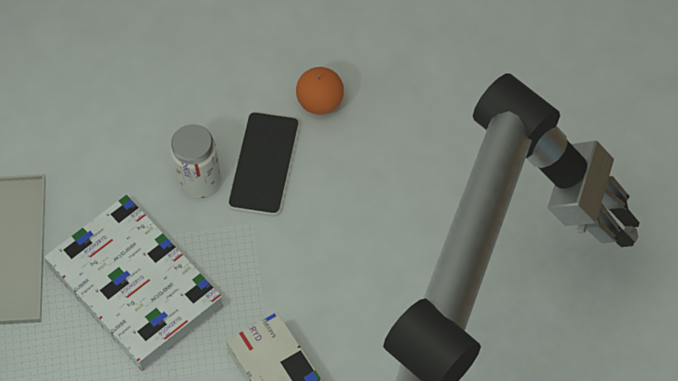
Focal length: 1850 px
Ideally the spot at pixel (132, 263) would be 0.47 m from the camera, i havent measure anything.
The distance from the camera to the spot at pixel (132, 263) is 2.5 m.
